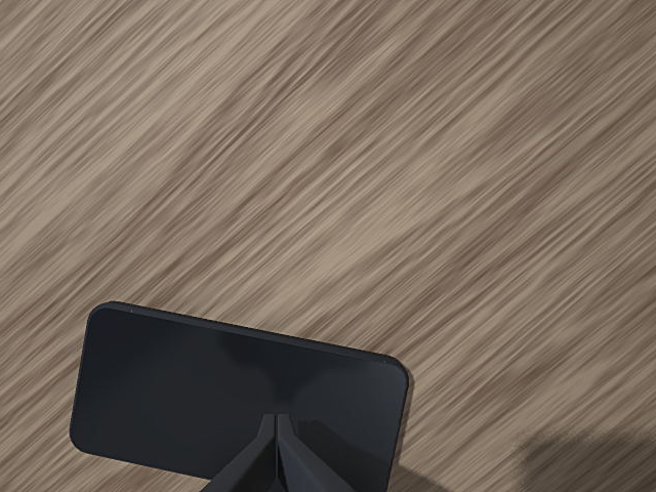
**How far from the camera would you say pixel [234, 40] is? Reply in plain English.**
Estimated at 16.1 centimetres.

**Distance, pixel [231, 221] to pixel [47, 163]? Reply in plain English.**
About 9 centimetres.

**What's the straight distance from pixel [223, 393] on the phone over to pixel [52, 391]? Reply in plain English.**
Approximately 8.5 centimetres.

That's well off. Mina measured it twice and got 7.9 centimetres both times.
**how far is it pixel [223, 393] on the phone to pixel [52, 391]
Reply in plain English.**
It comes to 7.9 centimetres.

